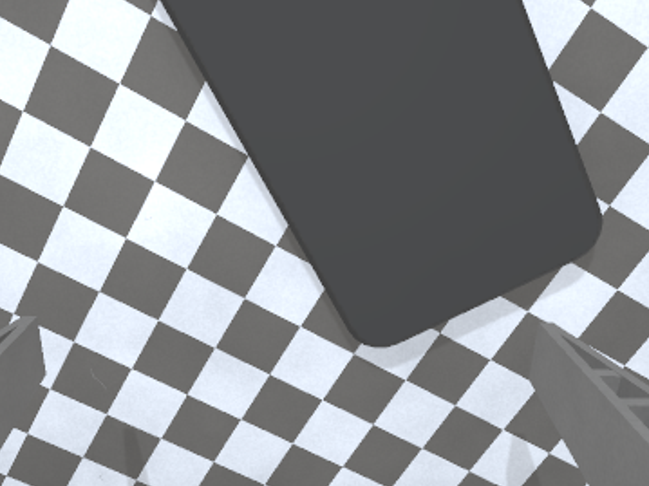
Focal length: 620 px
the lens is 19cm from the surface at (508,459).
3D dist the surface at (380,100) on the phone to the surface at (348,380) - 8cm.
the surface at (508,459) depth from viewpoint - 19cm.
